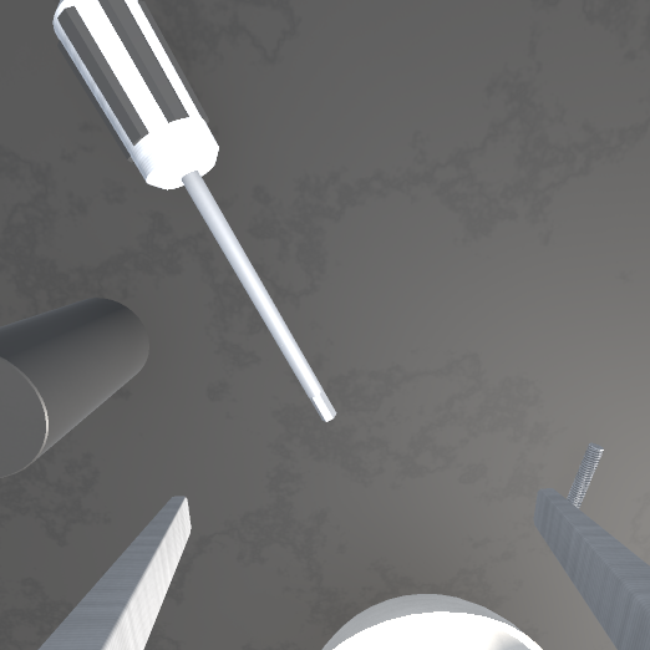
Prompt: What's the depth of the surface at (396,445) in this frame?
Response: roughly 14.5cm

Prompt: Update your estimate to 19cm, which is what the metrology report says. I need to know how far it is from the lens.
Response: 19cm

